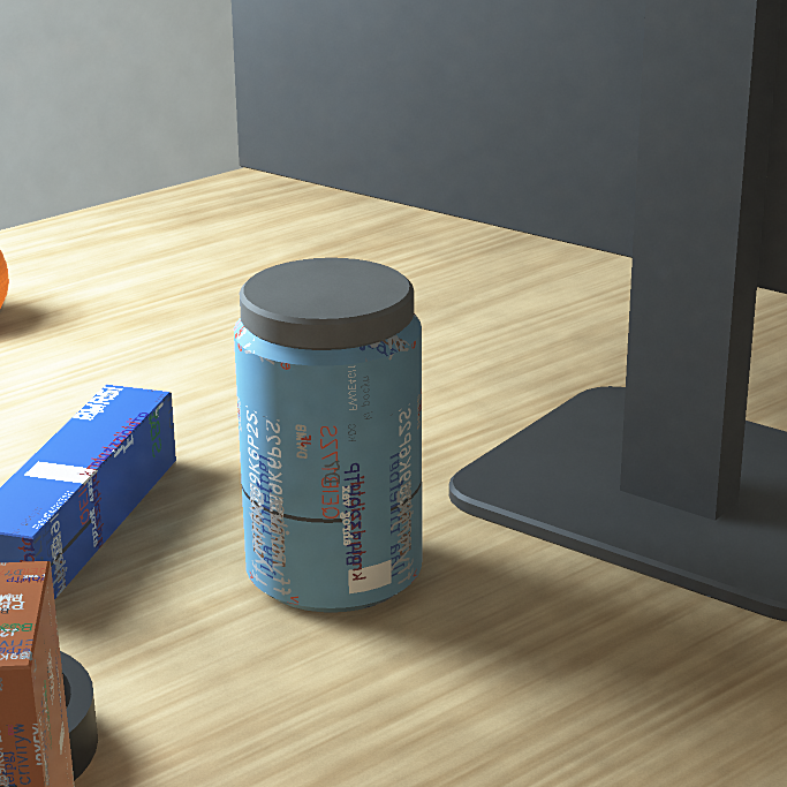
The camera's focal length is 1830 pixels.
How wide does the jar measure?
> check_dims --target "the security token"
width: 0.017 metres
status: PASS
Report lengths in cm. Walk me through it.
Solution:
Depth ≈ 84.7 cm
Edge pixels: (240, 435), (421, 435)
Size in pixels = 421 - 240 = 181 px
Actual size = depth * size in pixels / focal length = 84.7 * 181 / 1830 = 8.4 cm
